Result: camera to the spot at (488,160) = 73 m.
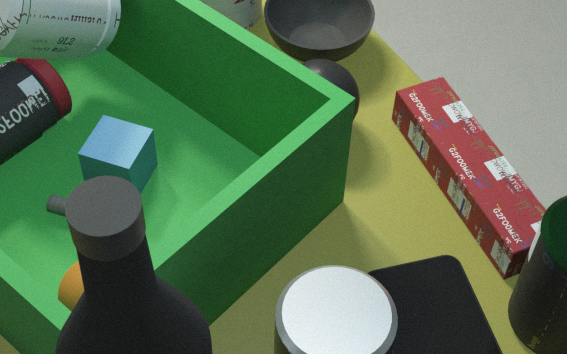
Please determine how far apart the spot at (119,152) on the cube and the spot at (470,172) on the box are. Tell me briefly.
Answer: Just about 27.3 cm.
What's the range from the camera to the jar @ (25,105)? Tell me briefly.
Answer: It's roughly 72.8 cm from the lens.
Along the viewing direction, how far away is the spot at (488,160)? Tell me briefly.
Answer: It looks closer to 73 cm, so I'd double-check that 73 m.
